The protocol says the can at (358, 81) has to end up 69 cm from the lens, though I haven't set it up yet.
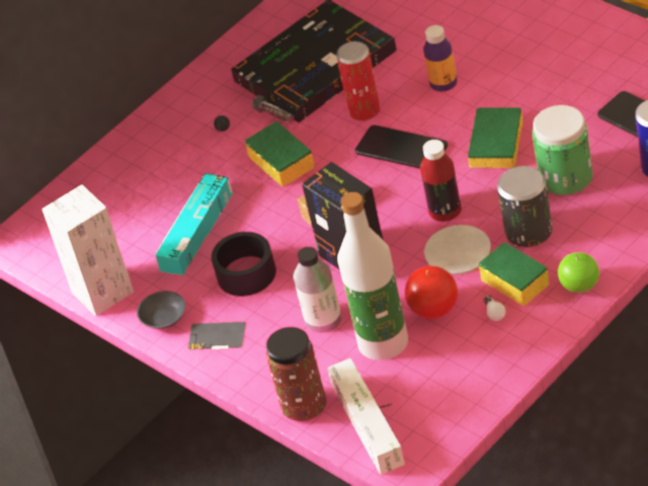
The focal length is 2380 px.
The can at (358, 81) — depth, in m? 3.85 m.
